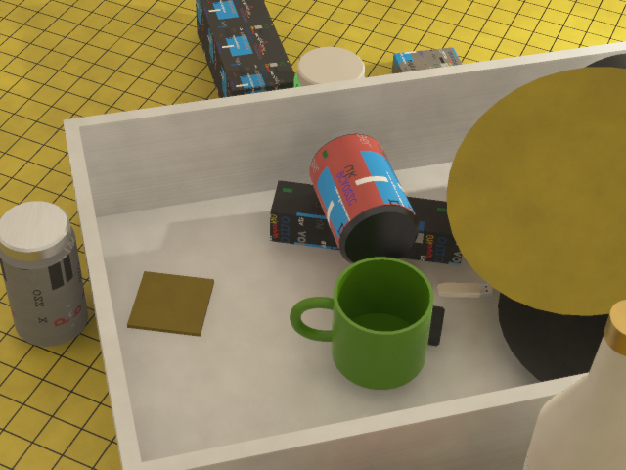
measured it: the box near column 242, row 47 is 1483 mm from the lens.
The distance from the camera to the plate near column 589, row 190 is 1213 mm.
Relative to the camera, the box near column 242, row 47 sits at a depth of 1483 mm.
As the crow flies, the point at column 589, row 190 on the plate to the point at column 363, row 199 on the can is 242 mm.
